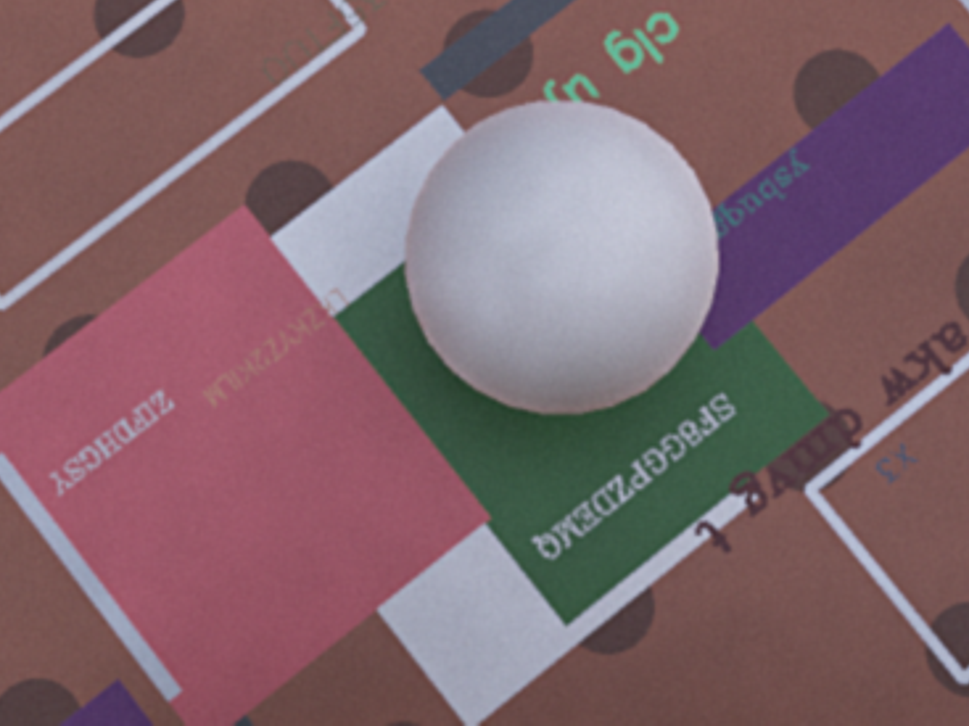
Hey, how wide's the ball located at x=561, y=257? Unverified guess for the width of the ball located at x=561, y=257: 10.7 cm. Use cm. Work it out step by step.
Depth ≈ 52.5 cm
Edges: (407, 257), (716, 257)
Apparent size = 716 − 407 = 309 px
Focal length ≈ 2960 px
True size = depth × apparent size ÷ focal length = 52.5 × 309 ÷ 2960 = 5.5 cm
